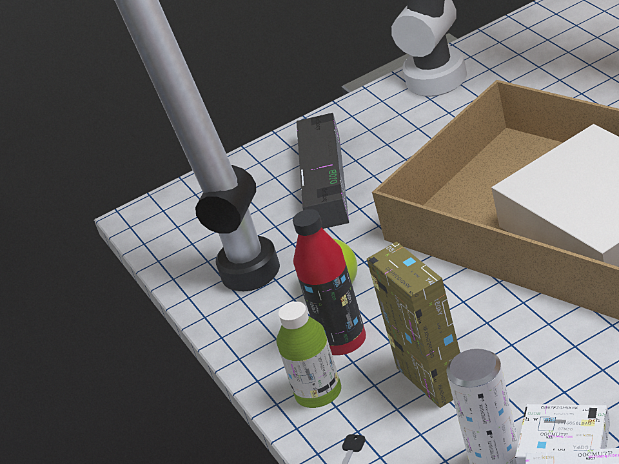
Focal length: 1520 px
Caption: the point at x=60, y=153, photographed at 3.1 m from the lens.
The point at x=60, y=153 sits 3.1 m from the camera.
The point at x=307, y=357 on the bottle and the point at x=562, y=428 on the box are 0.2 m apart.
